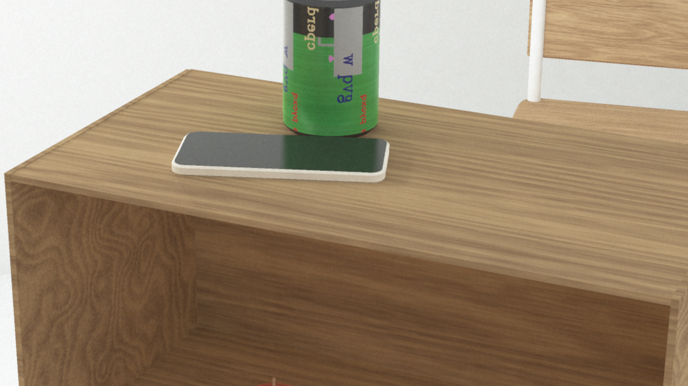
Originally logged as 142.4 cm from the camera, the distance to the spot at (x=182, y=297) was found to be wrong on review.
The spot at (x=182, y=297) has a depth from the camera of 150.1 cm.
